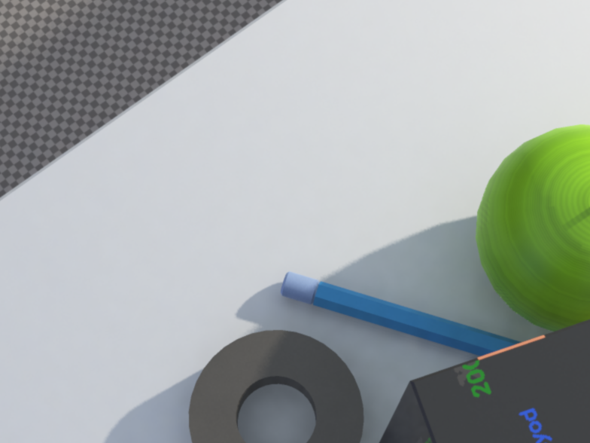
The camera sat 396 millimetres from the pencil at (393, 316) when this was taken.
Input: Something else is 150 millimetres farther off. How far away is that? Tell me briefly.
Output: Going by the figure you gave, it's 546 millimetres.
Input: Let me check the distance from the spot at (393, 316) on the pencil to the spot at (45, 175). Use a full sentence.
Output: In the real scene, the spot at (393, 316) on the pencil and the spot at (45, 175) are separated by 117 millimetres, point to point.
